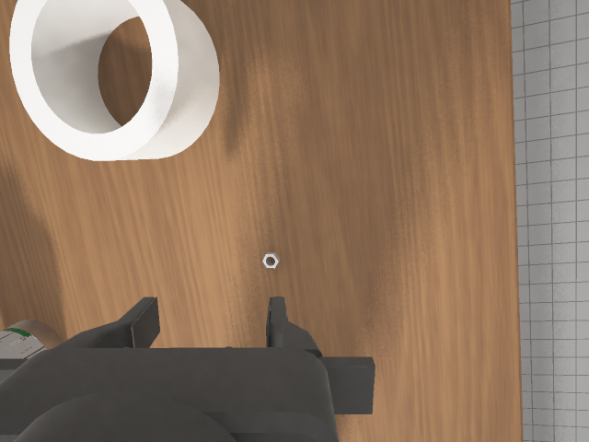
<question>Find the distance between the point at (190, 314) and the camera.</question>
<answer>25.9 centimetres</answer>
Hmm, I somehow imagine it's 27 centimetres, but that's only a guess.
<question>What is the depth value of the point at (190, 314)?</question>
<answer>25.9 centimetres</answer>
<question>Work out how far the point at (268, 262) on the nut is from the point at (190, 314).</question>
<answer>7.7 centimetres</answer>
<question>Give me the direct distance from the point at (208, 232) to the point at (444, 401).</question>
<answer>19.5 centimetres</answer>
